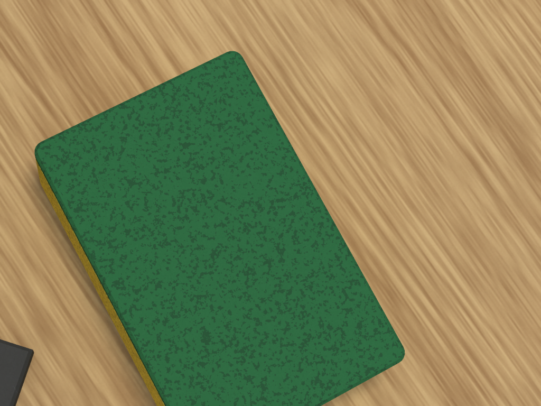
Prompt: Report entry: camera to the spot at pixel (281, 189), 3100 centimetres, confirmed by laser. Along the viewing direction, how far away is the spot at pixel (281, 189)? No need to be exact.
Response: That 3100 centimetres doesn't fit this picture. I'd estimate 44 centimetres.

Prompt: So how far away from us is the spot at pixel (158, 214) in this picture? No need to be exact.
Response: 43 centimetres.

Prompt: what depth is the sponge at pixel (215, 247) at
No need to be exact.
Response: 43 centimetres.

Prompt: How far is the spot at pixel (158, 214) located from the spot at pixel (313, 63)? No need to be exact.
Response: 10 centimetres.

